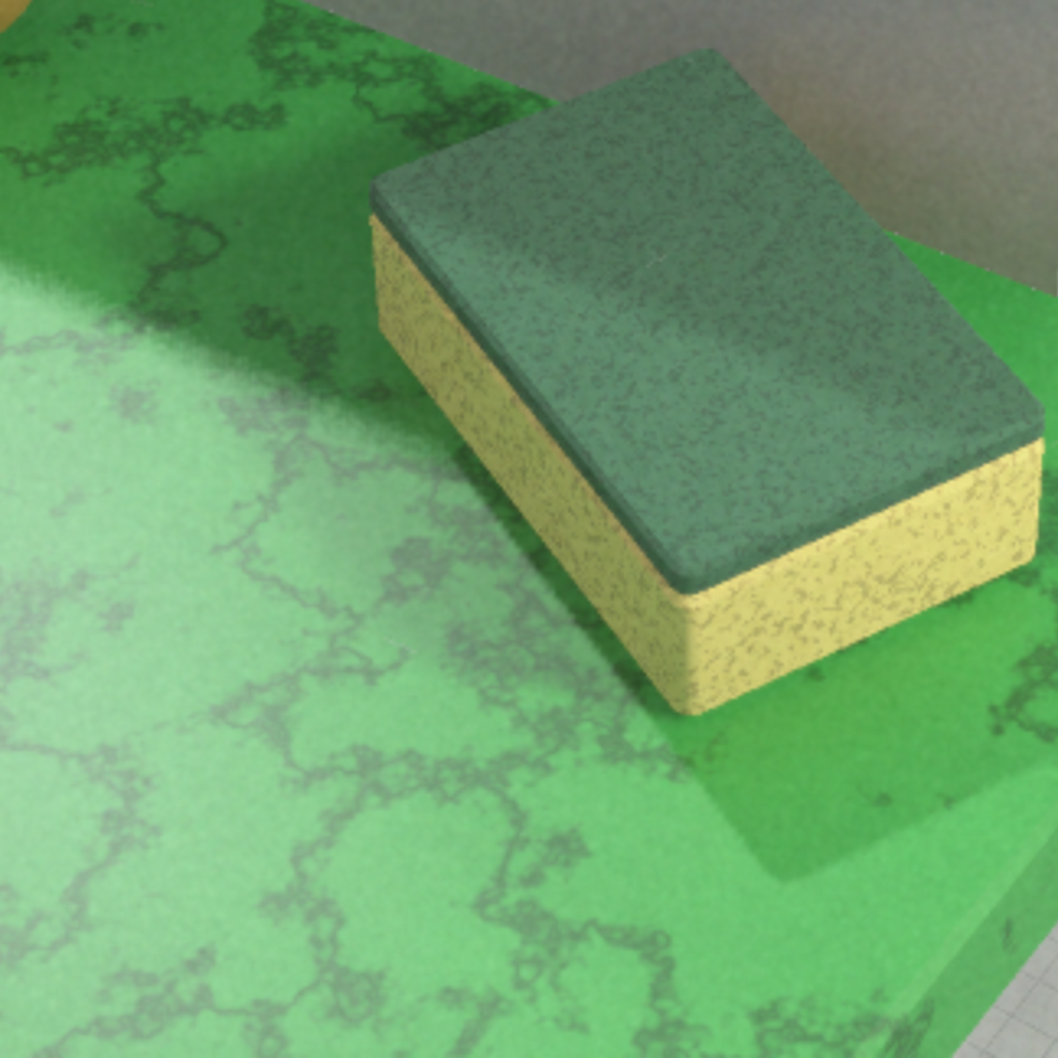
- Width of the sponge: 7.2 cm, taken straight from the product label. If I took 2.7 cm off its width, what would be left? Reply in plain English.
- Going by the figure you gave, it's 4.5 cm.
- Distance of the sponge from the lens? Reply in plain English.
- 63.5 cm from the camera.
